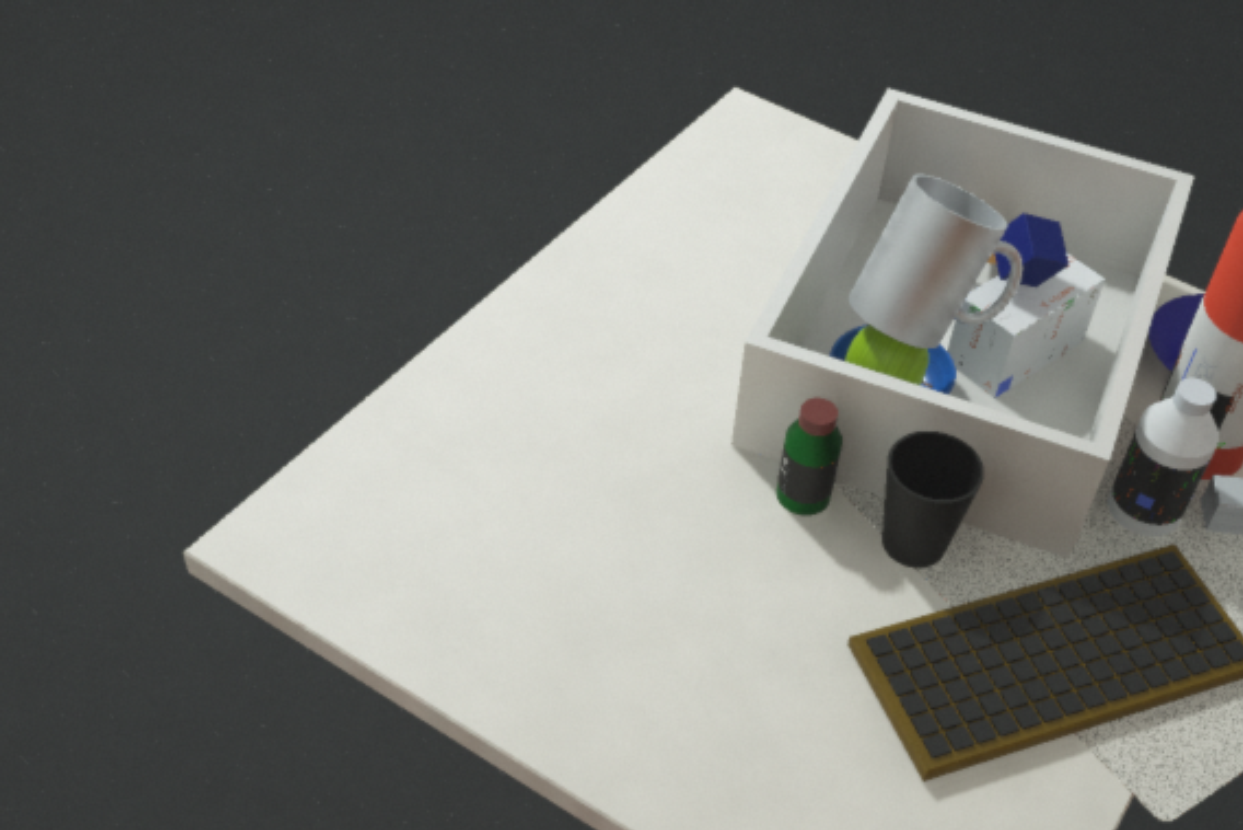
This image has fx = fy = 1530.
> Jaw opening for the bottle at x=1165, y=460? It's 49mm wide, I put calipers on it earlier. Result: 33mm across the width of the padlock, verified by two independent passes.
49mm
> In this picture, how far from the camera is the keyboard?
Roughly 931mm
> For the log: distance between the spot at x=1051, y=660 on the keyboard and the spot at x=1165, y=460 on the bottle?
Roughly 153mm
